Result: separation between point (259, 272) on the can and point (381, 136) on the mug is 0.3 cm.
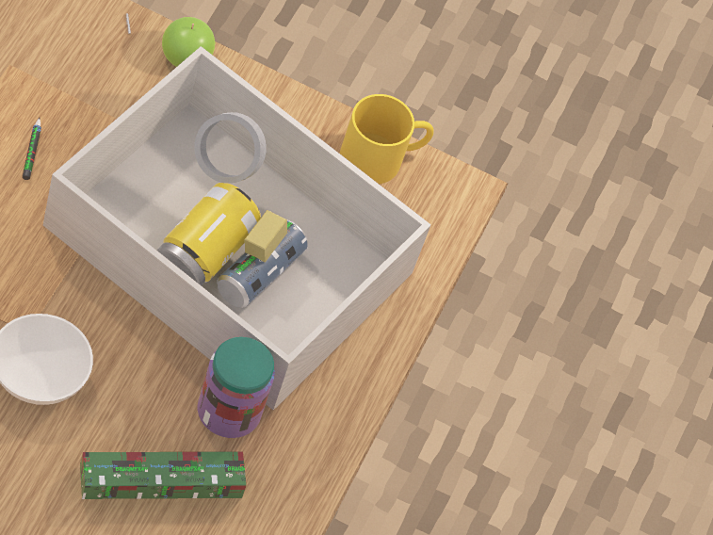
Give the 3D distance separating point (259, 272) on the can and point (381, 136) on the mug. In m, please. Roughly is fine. About 0.3m, going by the photo. Is 0.3 cm a typo?
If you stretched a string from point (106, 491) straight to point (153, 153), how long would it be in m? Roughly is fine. approx. 0.5m
